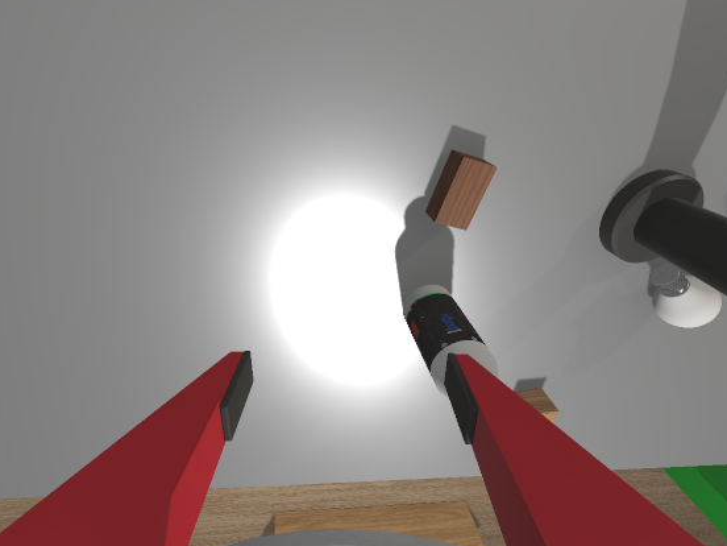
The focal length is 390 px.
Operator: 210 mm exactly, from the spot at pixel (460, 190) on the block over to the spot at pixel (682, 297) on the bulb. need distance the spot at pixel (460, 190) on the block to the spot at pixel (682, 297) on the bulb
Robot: 210 mm.
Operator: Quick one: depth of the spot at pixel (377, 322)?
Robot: 310 mm.
